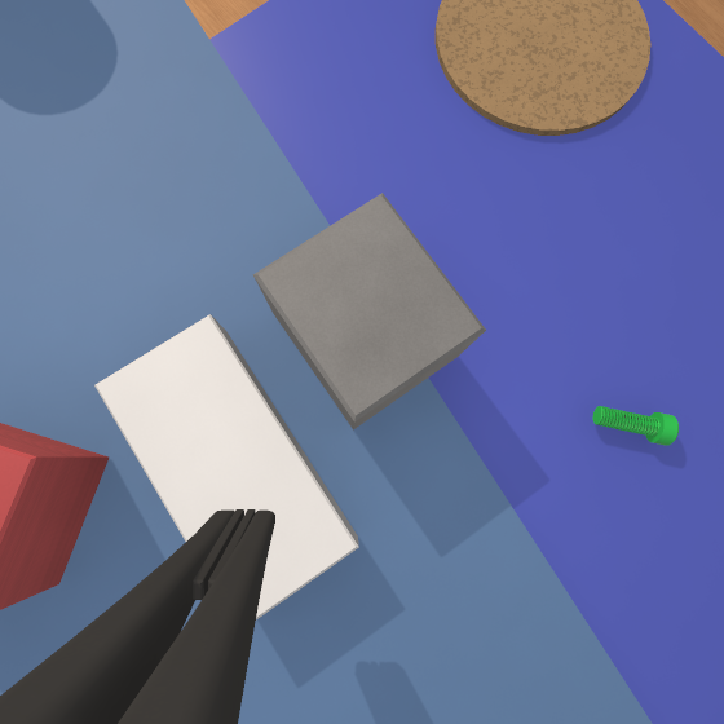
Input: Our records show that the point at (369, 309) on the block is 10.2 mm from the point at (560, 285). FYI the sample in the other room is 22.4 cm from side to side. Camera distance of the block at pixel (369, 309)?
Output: 16.3 cm
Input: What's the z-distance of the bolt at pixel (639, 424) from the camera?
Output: 19.9 cm
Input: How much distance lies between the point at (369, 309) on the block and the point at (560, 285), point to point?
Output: That 10.2 mm doesn't fit this picture. I'd estimate 10.2 cm.
